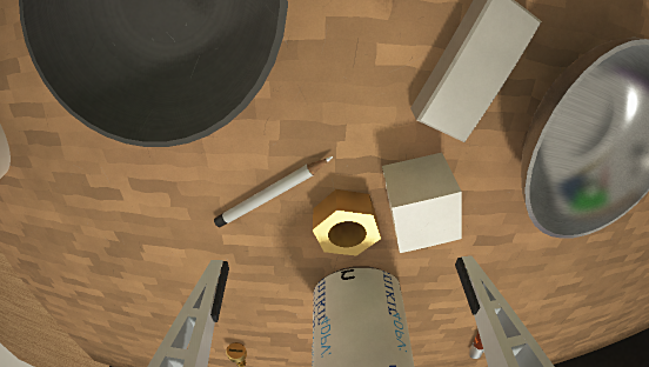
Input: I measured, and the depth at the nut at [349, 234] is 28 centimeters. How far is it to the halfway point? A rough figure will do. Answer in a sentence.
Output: That would be 14 centimeters.
